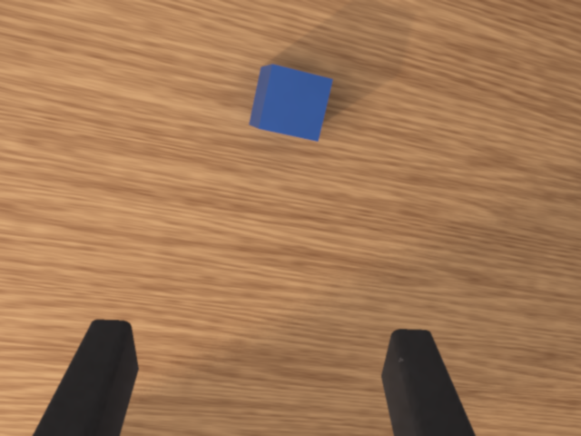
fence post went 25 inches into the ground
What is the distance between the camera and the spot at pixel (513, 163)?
16.4 inches
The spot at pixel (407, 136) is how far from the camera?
15.3 inches
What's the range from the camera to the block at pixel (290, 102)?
12.6 inches
